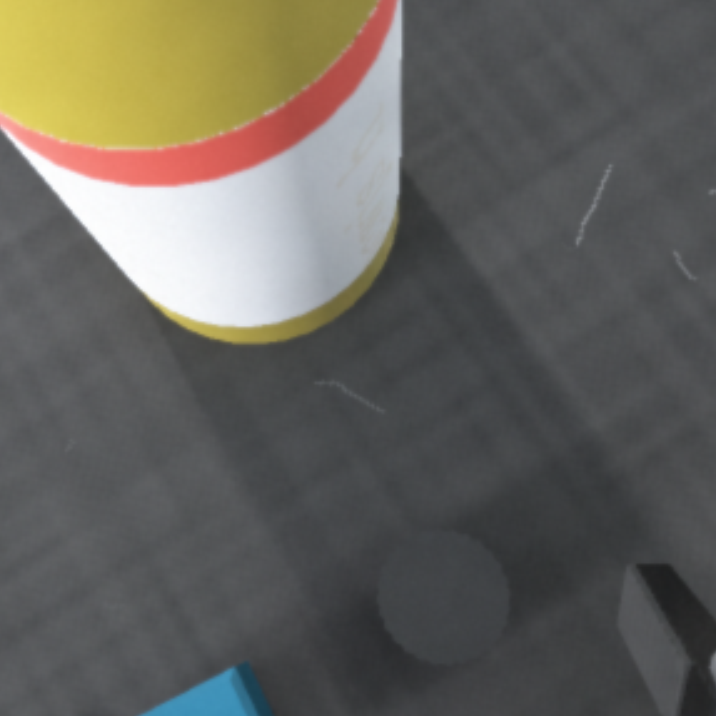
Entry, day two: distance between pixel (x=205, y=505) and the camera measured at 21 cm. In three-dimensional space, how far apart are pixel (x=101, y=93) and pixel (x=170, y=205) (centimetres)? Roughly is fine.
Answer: 3 cm
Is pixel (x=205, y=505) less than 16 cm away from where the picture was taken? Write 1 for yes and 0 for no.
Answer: 0
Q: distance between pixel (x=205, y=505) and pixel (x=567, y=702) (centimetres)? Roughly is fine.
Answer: 8 cm
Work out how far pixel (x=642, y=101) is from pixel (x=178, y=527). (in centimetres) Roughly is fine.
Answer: 13 cm
